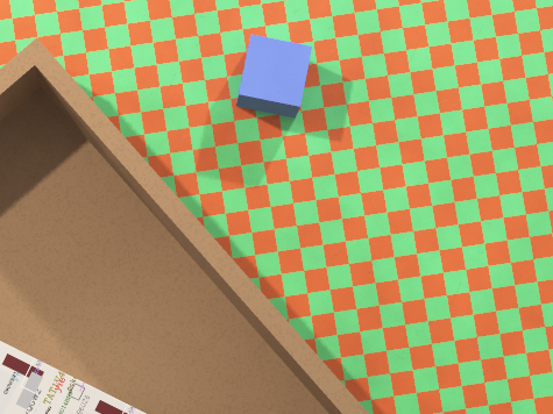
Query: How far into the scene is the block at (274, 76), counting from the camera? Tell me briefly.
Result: 1.25 m.
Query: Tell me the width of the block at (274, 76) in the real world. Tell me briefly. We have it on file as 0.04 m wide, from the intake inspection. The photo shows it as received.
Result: 0.04 m
